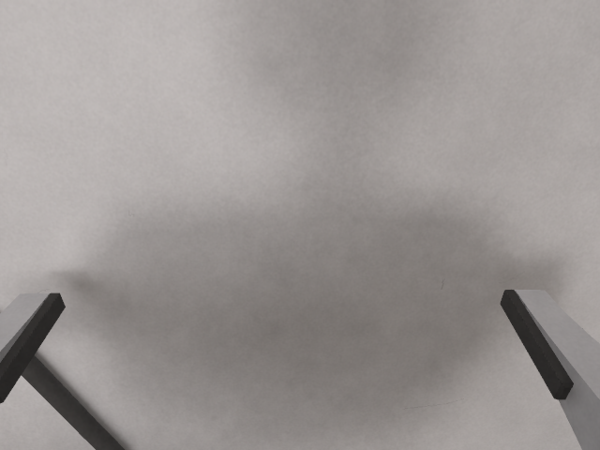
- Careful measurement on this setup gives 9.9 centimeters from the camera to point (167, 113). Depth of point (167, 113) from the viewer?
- 9.9 centimeters
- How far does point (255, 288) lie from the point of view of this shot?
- 12 centimeters
